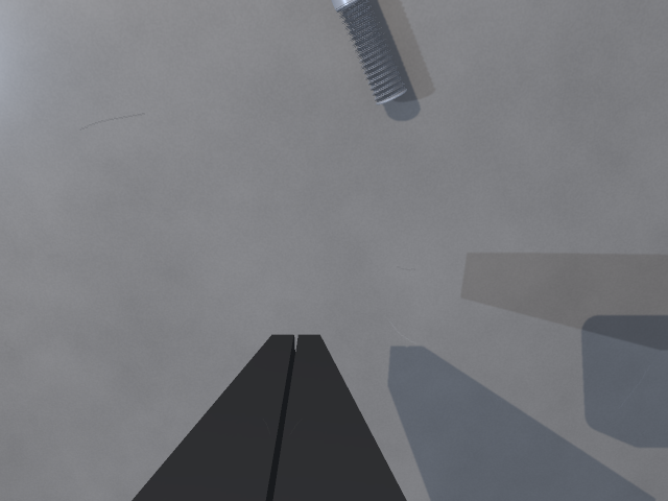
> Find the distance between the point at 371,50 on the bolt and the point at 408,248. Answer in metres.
0.065
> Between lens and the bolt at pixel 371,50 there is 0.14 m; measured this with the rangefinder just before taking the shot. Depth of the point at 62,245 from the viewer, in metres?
0.173
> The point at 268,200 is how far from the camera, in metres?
0.167
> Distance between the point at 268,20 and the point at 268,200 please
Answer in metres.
0.052
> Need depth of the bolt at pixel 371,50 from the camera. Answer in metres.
0.14
